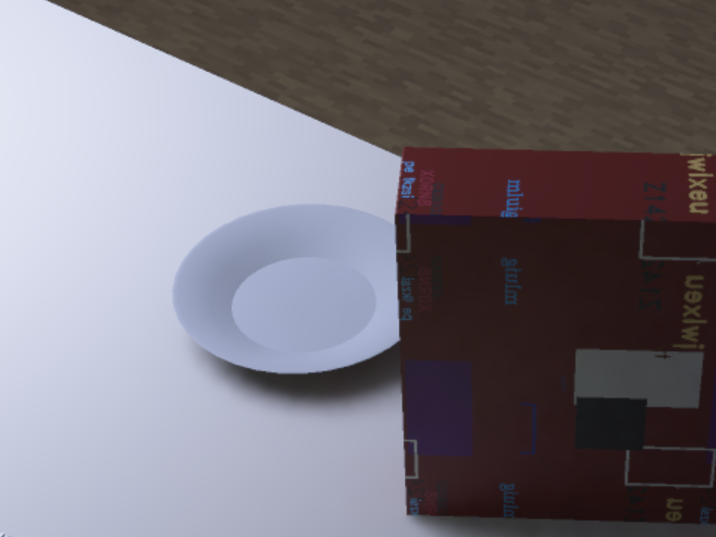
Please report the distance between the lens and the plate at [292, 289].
about 123.9cm

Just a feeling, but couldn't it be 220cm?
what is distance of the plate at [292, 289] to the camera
about 123.9cm

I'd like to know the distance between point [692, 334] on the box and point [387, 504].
about 20.8cm

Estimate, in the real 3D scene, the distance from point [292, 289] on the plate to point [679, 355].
about 30.8cm

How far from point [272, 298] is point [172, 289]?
about 6cm

